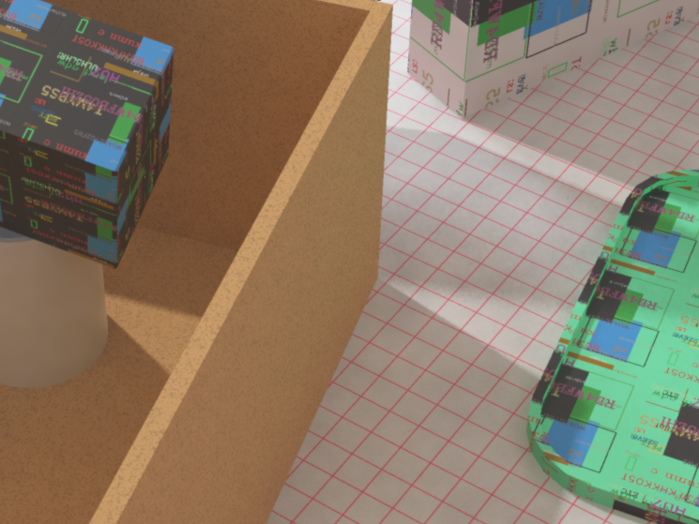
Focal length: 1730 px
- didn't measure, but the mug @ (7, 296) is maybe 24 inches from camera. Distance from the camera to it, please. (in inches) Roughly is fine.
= 31
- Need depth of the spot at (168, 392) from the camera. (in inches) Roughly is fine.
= 24
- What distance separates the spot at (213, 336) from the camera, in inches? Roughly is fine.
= 24
